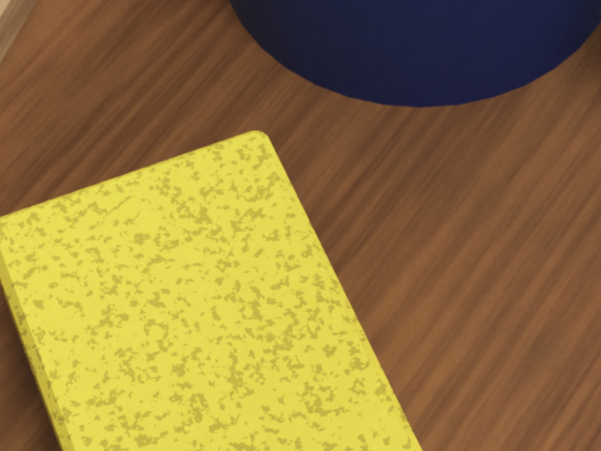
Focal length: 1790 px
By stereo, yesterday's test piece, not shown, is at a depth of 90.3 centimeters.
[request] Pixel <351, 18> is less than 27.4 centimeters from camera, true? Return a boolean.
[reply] False
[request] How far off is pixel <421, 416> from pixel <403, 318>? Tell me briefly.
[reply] My estimate is 2.4 centimeters.
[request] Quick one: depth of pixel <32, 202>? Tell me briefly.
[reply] About 41.2 centimeters.
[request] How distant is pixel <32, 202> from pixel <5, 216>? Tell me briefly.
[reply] Close to 4.8 centimeters.
